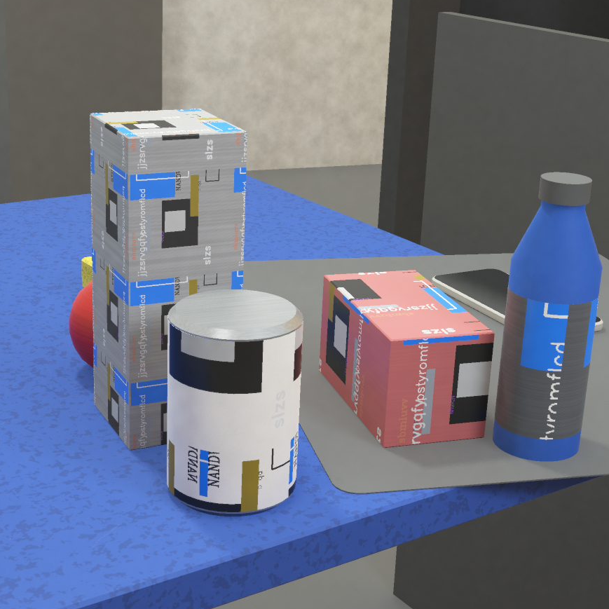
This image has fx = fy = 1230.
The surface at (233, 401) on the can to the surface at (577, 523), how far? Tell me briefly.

Approximately 0.931 meters.

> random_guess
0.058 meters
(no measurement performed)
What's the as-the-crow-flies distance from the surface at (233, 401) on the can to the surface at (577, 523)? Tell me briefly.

It's about 0.931 meters.

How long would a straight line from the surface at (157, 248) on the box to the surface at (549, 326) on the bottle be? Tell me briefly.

Roughly 0.235 meters.

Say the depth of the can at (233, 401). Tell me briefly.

0.651 meters from the camera.

